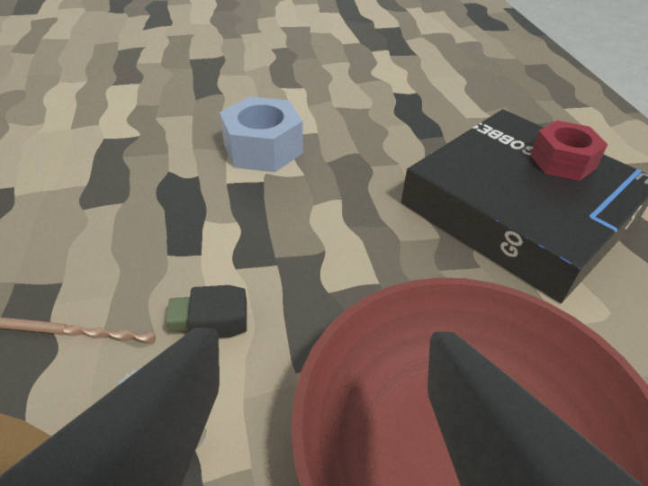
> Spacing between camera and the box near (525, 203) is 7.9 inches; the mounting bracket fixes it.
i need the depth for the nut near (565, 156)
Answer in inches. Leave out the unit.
8.1
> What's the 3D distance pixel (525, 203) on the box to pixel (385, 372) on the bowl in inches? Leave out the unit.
3.6
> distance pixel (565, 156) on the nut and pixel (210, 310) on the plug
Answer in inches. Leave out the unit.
6.1
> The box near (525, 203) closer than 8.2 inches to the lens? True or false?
true
